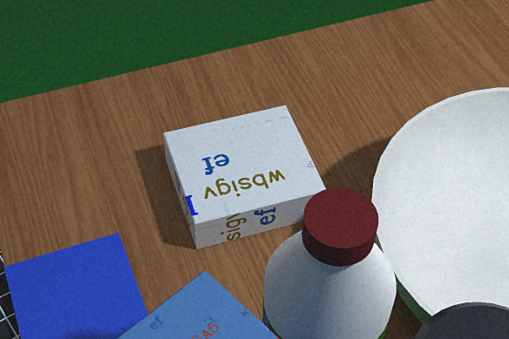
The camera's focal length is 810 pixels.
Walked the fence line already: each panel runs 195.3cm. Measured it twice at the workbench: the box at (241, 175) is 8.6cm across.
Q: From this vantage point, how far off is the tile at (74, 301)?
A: 46.6cm
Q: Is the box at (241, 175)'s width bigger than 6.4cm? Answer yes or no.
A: yes
